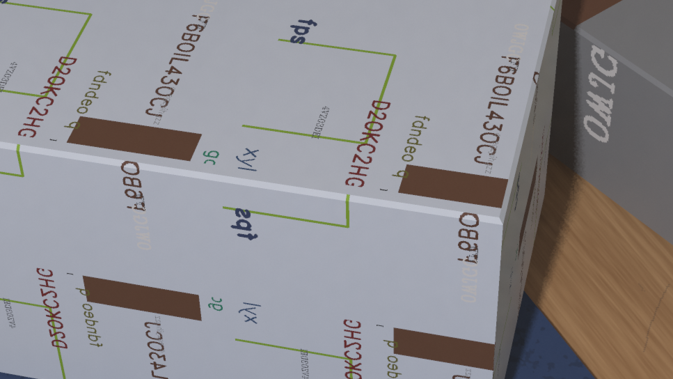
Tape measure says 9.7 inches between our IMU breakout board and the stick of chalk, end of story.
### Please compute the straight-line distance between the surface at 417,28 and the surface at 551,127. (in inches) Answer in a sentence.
Going straight from the surface at 417,28 to the surface at 551,127 covers 3 inches.

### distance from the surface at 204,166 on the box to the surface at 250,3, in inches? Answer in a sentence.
A string stretched from the surface at 204,166 on the box to the surface at 250,3 would measure 1.8 inches.

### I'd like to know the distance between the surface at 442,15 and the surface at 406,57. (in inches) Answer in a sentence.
As the crow flies, the surface at 442,15 to the surface at 406,57 is 0.6 inches.

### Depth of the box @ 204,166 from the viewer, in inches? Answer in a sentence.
The box @ 204,166 has a depth from the camera of 11.2 inches.

